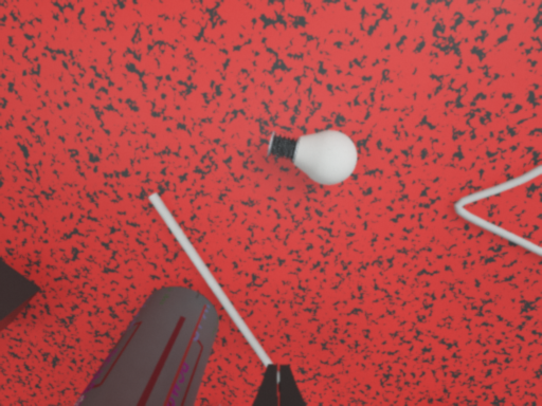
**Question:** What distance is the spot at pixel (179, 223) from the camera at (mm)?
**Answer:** 191

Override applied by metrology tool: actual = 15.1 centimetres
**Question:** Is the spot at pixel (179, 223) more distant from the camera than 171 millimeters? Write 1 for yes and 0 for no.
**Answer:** 0

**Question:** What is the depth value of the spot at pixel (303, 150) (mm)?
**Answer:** 117

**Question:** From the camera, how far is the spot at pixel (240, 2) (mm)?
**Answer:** 115

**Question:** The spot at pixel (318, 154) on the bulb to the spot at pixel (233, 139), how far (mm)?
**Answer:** 40

